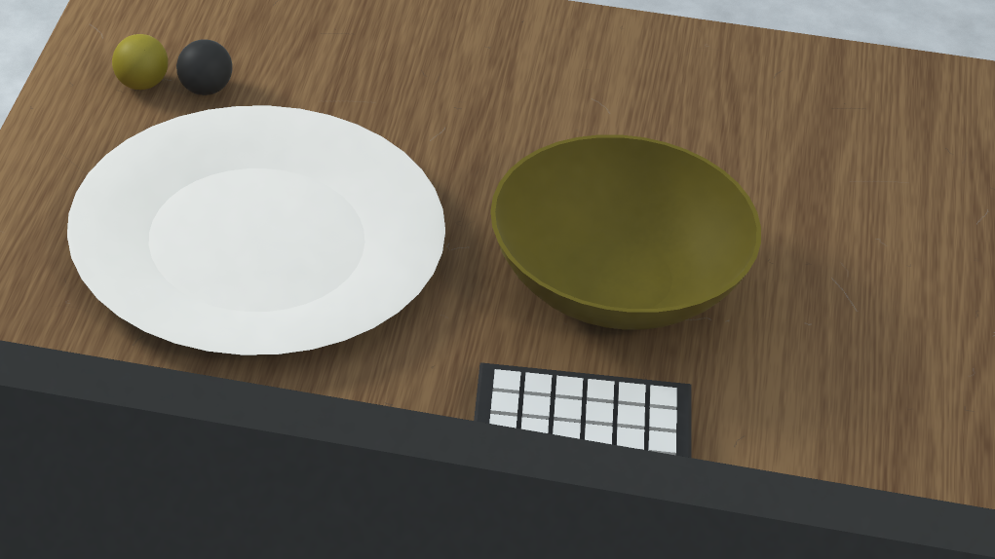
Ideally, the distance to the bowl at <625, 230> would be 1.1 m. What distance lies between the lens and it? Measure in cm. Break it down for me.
Actual span ≈ 17.0 cm
Opposite edges: (491, 216), (759, 248)
Apparent span = √((759 - 491)² + (248 - 216)²) = 270 px
Focal length ≈ 2220 px
Depth = focal length × actual span / apparent span = 2220 × 17.0 / 270 = 139.8 cm
